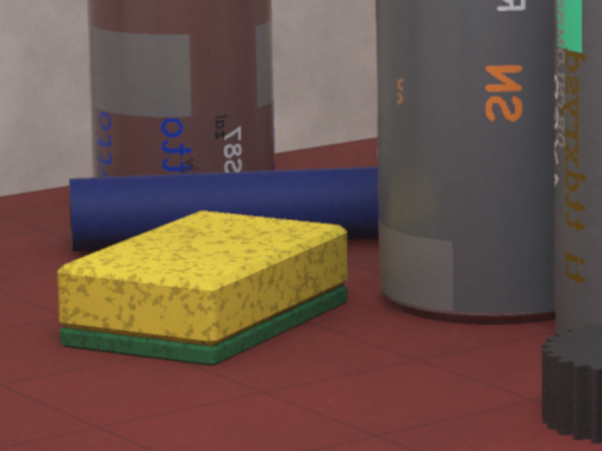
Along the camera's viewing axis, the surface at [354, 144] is 1276 millimeters out.
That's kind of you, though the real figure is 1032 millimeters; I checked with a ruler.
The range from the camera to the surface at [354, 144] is 1032 millimeters.
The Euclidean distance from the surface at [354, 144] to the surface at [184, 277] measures 263 millimeters.
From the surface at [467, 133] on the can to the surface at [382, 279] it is 53 millimeters.
